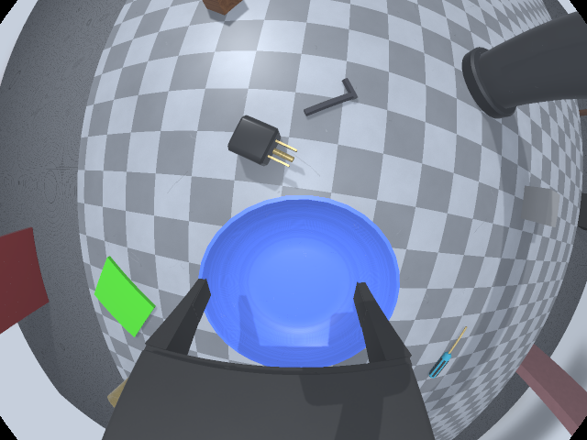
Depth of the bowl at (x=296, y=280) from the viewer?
194mm

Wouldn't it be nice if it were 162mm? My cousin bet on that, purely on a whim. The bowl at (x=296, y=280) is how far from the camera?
194mm

